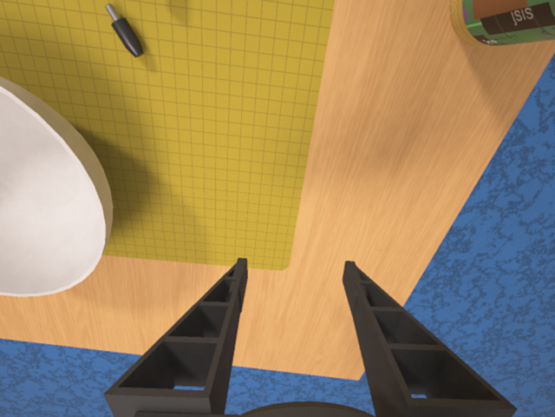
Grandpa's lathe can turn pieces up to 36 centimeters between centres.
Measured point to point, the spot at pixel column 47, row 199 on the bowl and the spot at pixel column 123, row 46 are 16.4 centimeters apart.
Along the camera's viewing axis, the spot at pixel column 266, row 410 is 7.1 centimeters out.
